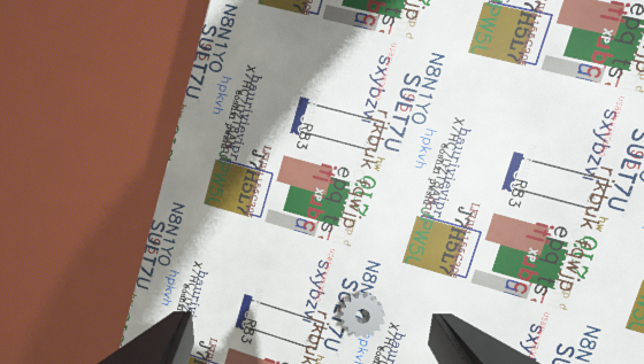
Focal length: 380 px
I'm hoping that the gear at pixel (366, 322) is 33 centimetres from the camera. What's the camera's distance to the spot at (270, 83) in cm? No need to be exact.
It's roughly 30 centimetres from the lens.

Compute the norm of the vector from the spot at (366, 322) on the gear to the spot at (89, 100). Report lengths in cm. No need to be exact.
Approximately 116 centimetres.

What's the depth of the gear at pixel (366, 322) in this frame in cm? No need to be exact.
About 29 centimetres from the camera.

